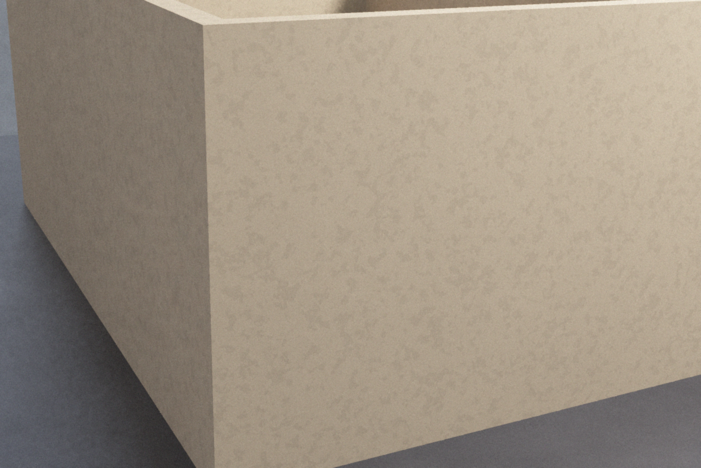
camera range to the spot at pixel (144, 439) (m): 0.414
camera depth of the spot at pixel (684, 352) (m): 0.468
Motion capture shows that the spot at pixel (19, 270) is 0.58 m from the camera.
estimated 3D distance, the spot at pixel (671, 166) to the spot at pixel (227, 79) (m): 0.199
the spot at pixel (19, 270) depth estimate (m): 0.58
